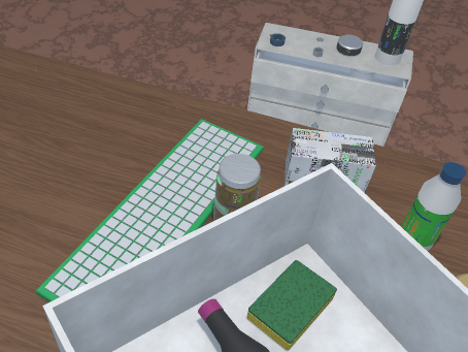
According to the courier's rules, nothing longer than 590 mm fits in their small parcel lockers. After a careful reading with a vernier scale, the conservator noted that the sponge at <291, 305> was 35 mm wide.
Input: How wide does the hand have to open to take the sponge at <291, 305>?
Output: 35 mm.
